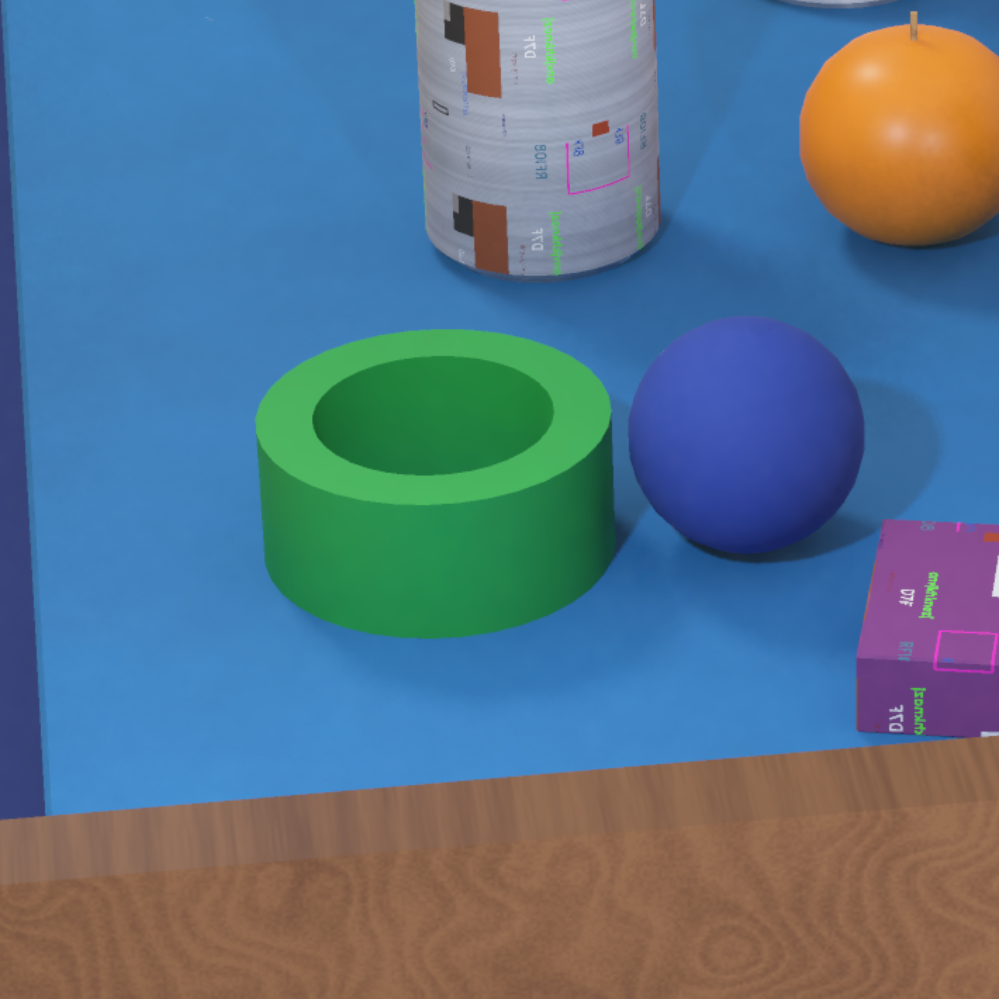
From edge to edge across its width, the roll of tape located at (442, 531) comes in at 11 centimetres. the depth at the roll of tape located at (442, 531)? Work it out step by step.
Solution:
Physical size ~ 11.0 cm (given)
Edges: (261, 489), (612, 478)
Size in pixels = sqrt((612 - 261)**2 + (489 - 478)**2) = 351 px
Focal length ~ 5670 px
Distance = focal length * physical size / size in pixels = 5670 * 11.0 / 351 = 177.7 cm
